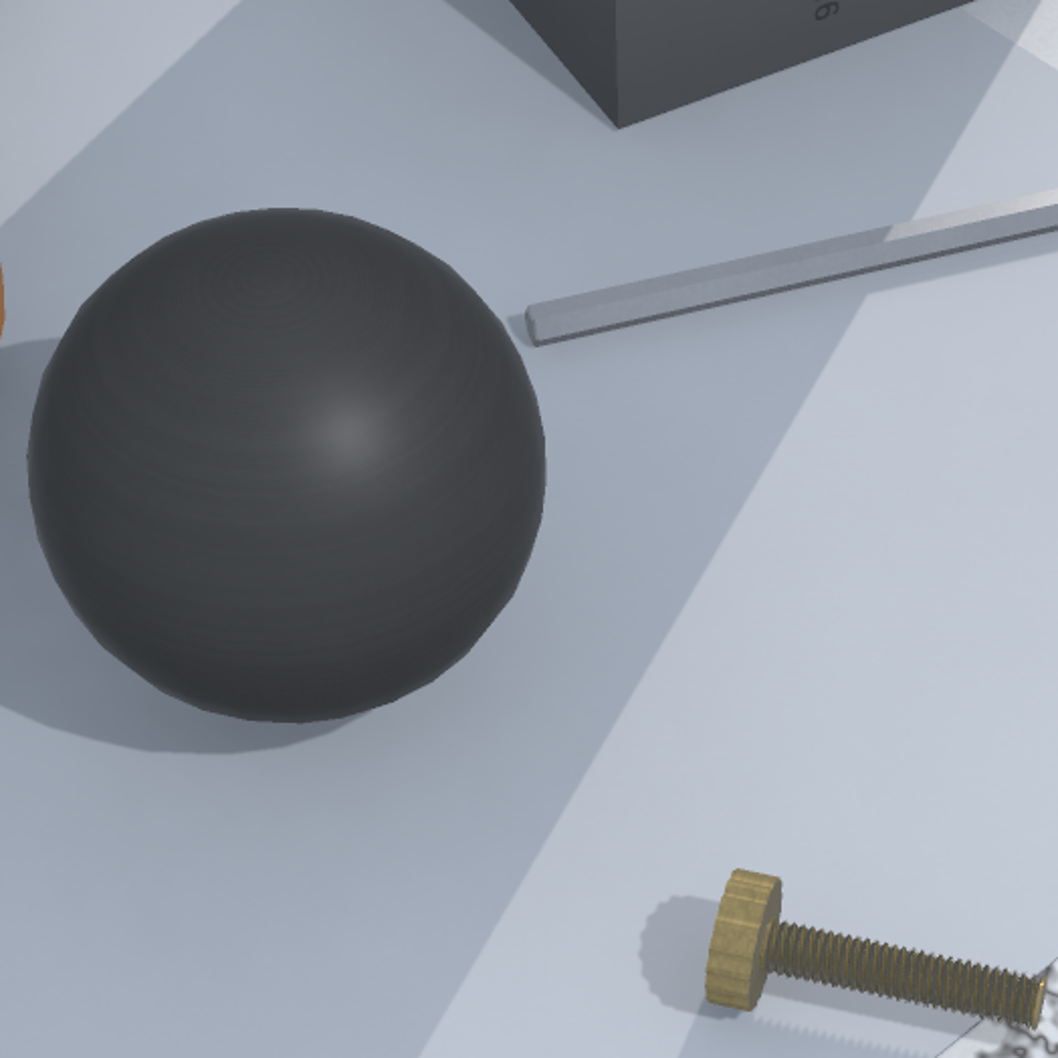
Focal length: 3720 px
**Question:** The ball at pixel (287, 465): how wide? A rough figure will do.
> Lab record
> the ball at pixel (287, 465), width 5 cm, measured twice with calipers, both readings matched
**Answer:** 5 cm

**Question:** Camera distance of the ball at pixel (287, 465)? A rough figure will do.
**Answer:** approx. 35 cm

